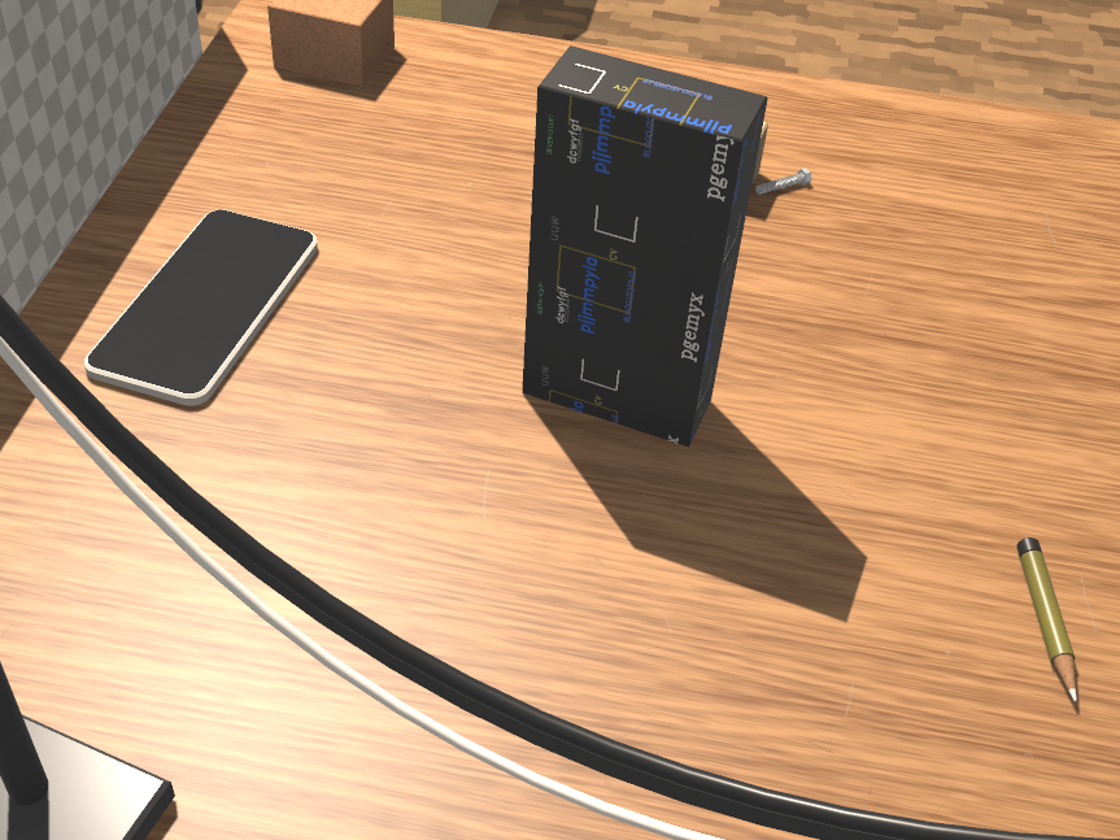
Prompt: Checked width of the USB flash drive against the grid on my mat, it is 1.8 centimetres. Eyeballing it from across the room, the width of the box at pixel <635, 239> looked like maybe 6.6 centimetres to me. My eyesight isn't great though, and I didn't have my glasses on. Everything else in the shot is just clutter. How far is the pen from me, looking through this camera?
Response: 63.2 centimetres

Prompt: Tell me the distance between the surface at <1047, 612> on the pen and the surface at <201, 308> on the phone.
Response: 45.4 centimetres

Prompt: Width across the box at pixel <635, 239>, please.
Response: 9.6 centimetres

